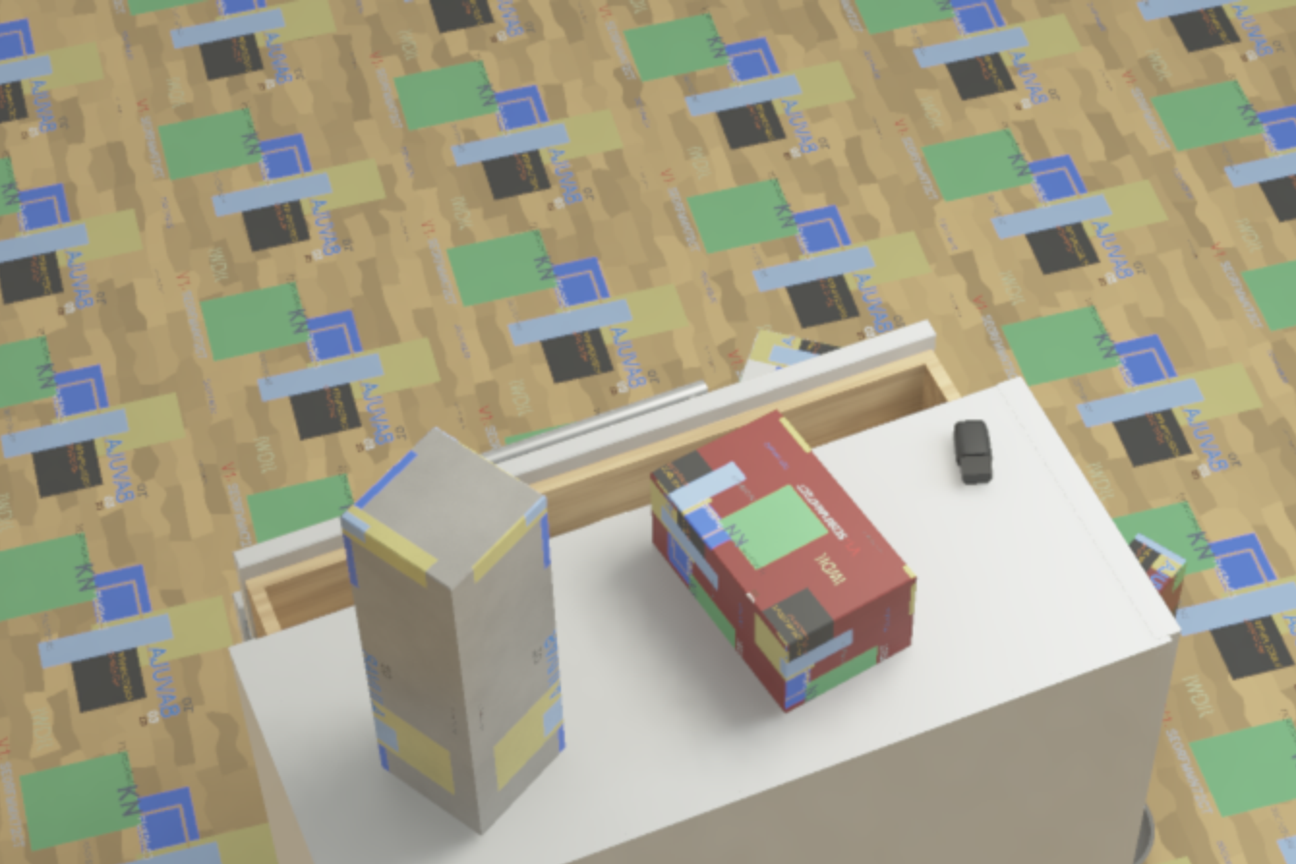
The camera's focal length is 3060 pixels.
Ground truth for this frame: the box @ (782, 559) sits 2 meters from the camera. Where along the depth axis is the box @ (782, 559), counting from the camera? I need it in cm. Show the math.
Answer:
Distance ≈ 200.0 cm (your figure)
There's nothing to calculate: the depth is 200.0 cm.
